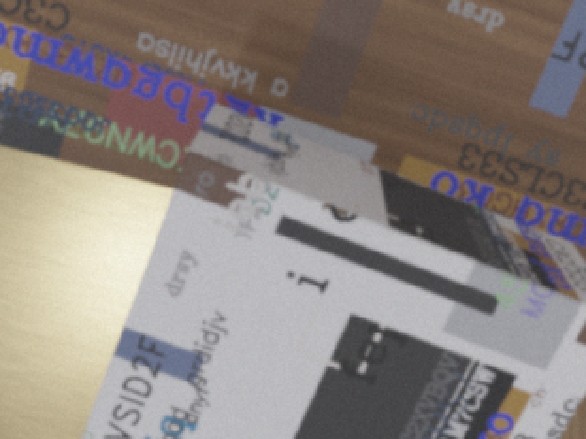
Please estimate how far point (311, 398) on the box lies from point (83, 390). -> 12.2 cm
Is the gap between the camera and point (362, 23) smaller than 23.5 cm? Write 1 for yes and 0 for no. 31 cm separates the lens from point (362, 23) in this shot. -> 0
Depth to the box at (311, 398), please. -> 28.6 cm
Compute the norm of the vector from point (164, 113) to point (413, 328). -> 12.4 cm
